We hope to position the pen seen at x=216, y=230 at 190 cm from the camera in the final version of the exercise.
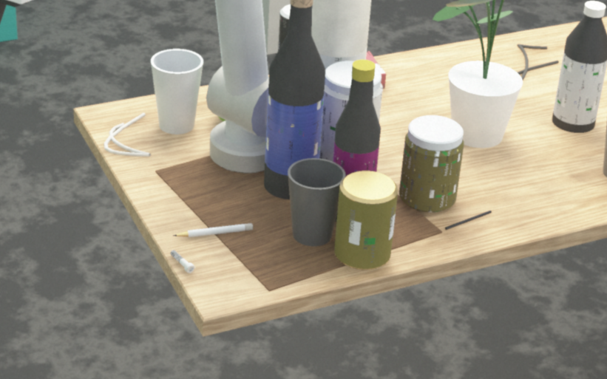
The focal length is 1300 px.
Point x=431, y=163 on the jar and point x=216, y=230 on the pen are 30 cm apart.
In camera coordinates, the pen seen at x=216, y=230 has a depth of 174 cm.
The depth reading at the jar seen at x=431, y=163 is 176 cm.
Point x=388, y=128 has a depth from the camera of 201 cm.
